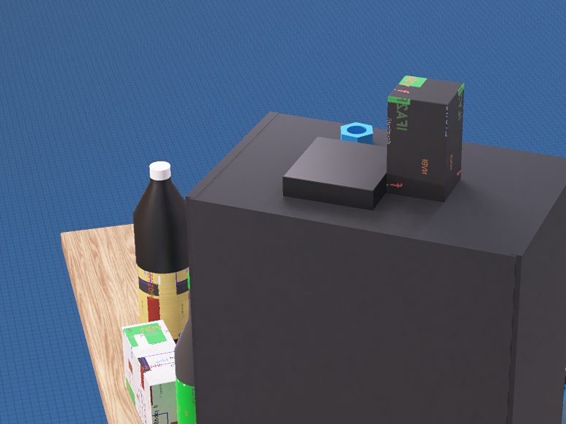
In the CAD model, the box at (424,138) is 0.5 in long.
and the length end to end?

Roughly 0.5 ft. The 0.5 in figure must have the wrong number or unit.

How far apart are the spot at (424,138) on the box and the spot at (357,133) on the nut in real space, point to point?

Approx. 0.6 ft

